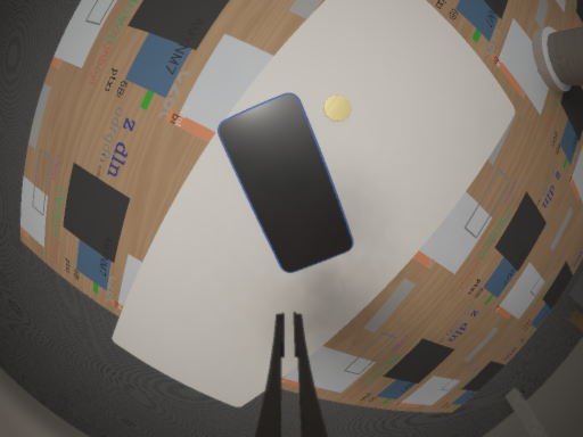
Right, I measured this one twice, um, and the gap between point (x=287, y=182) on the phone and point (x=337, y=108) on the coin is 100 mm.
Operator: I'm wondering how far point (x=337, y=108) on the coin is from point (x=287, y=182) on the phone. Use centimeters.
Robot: The answer is 10 centimetres.
